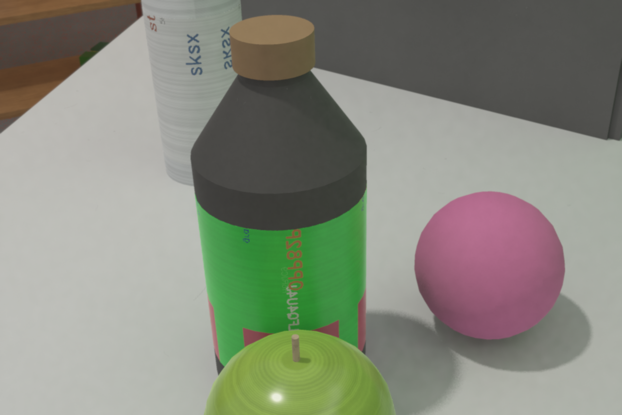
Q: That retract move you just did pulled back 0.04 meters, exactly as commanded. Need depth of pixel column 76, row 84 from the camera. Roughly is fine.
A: approximately 0.64 meters
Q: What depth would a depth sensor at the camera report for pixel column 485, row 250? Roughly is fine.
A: approximately 0.34 meters
